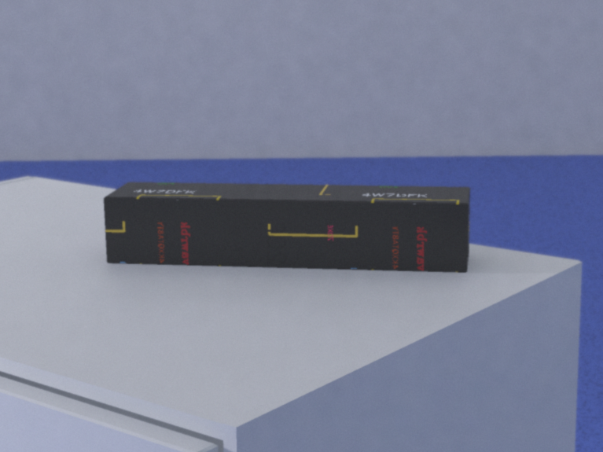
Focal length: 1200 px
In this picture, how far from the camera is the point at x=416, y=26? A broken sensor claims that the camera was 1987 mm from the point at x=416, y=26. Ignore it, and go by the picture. It's about 4297 mm away.
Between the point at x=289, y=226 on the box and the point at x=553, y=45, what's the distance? ~3799 mm
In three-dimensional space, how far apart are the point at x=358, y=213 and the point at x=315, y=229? Just about 26 mm.
